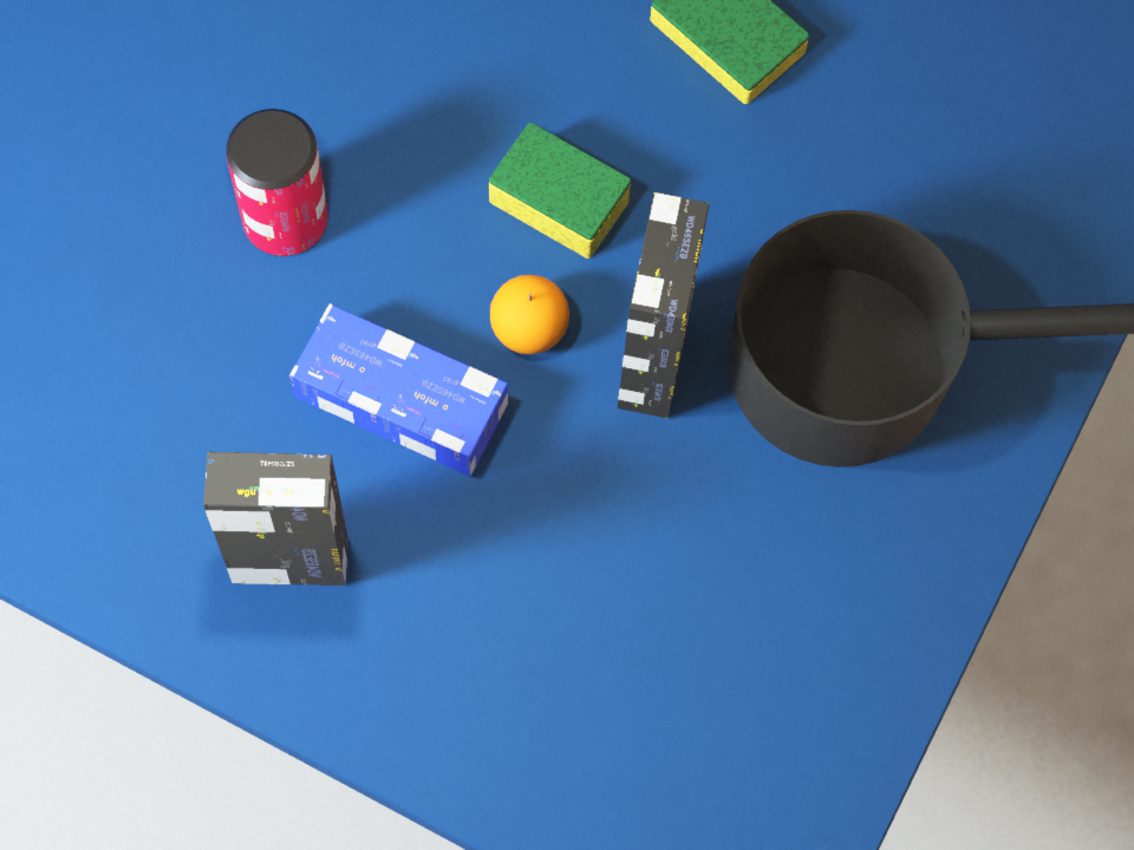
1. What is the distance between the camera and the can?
~1.68 m.
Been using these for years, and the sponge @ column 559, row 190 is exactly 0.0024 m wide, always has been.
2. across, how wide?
Roughly 0.07 m. The 0.0024 m figure must have the wrong number or unit.
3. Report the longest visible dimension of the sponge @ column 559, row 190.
~0.1 m.
